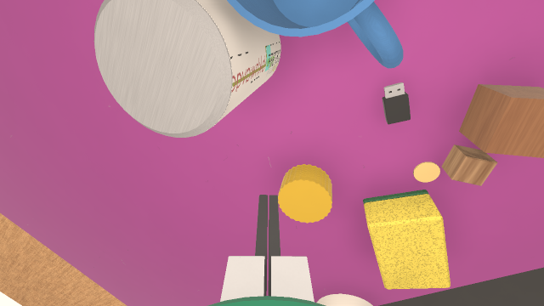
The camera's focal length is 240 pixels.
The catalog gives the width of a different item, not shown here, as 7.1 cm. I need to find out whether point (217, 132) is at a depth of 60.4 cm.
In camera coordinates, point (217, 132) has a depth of 25.3 cm.
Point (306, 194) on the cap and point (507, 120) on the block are 15.4 cm apart.
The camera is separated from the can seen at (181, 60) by 9.7 cm.
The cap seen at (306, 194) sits 22.9 cm from the camera.
